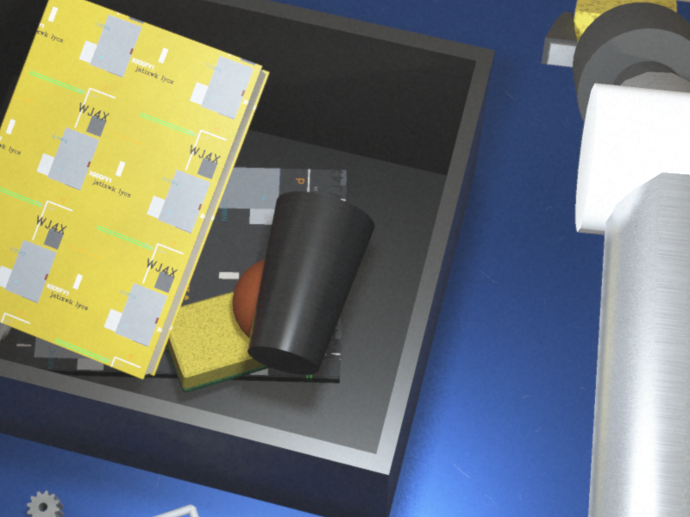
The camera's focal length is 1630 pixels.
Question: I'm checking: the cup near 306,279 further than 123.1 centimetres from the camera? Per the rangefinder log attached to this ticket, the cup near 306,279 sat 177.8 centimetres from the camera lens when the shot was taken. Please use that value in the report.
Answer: Yes.

